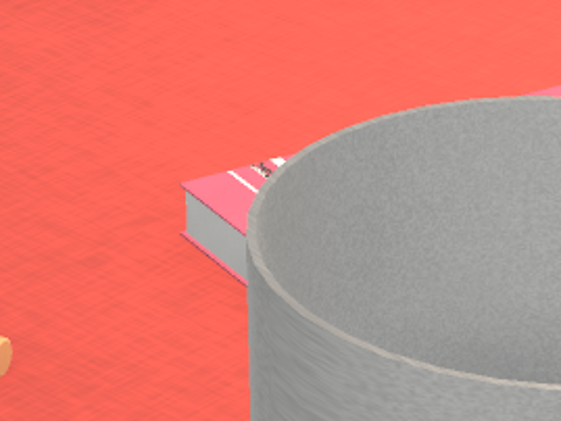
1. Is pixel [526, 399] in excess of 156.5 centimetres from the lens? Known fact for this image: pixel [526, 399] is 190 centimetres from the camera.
yes
